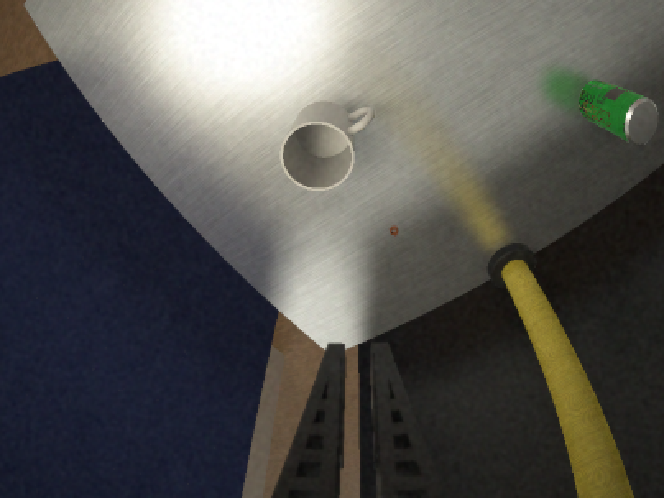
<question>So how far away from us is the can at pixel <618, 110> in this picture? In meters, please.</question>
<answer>Approximately 0.322 m.</answer>
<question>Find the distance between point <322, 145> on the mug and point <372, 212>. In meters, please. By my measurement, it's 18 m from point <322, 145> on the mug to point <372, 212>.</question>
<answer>That 18 m doesn't fit this picture. I'd estimate 0.13 m.</answer>
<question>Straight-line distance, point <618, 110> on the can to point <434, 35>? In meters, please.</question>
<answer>Approximately 0.263 m.</answer>
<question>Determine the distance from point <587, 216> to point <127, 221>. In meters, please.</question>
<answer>Approximately 0.921 m.</answer>
